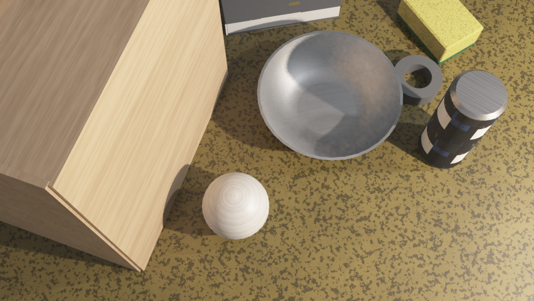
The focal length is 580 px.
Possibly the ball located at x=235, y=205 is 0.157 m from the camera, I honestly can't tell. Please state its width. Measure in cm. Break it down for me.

Depth ≈ 57.3 cm
Edges: (212, 229), (259, 182)
Size in pixels = √((259 − 212)² + (229 − 182)²) = 66 px
True size = depth × size in pixels / focal length = 57.3 × 66 / 580 = 6.5 cm
